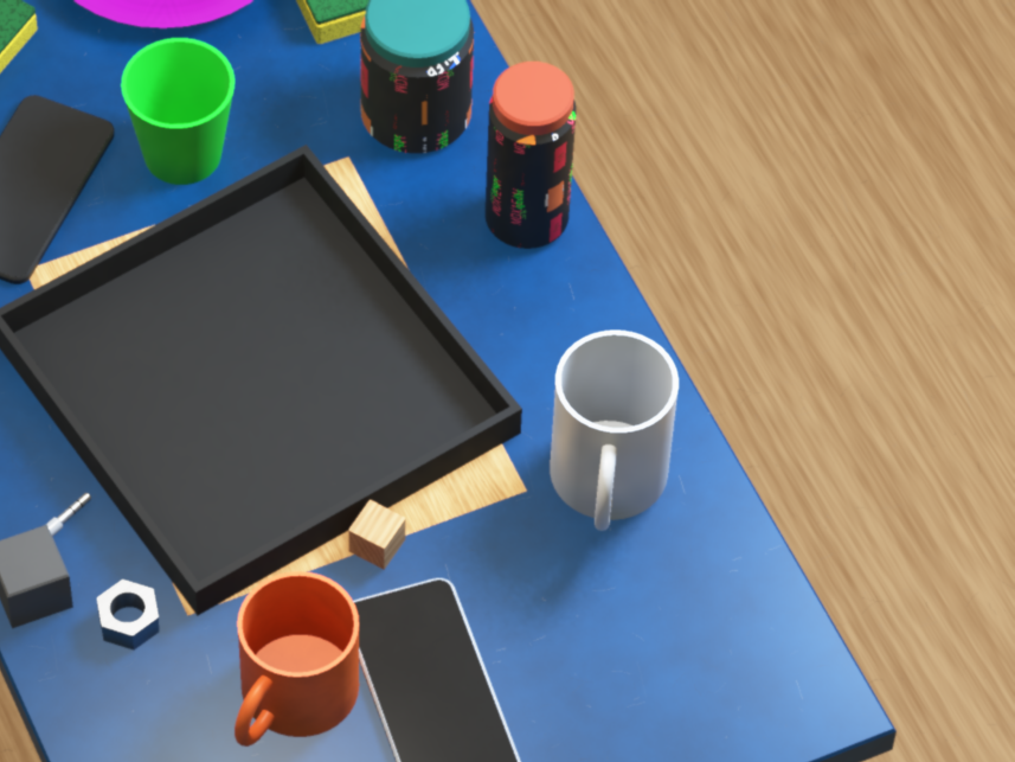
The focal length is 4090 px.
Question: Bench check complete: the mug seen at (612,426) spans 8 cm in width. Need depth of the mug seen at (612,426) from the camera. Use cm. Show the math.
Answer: Real span = 8.0 cm, as given
Edge pixels: (553, 426), (672, 434)
Apparent span = sqrt((672 - 553)**2 + (434 - 426)**2) = 119 px
Depth = focal length * real span / apparent span = 4090 * 8.0 / 119 = 275.0 cm
